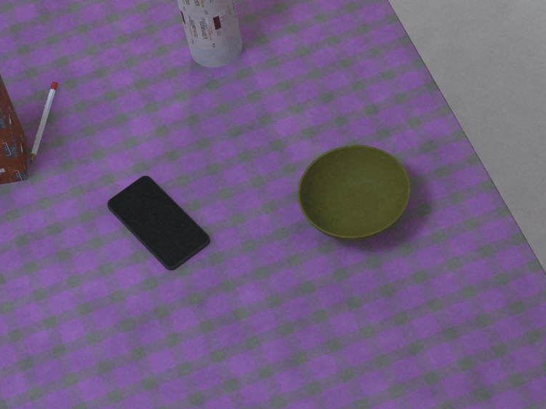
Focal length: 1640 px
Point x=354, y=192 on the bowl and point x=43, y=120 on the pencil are 0.46 meters apart.
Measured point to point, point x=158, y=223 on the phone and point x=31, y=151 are 0.23 meters apart.
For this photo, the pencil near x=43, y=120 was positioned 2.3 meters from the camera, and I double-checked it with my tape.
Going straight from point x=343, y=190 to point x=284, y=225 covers 0.09 meters.
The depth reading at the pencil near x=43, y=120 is 2.3 meters.
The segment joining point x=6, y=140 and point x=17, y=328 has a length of 0.25 meters.
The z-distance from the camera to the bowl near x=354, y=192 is 2.17 meters.
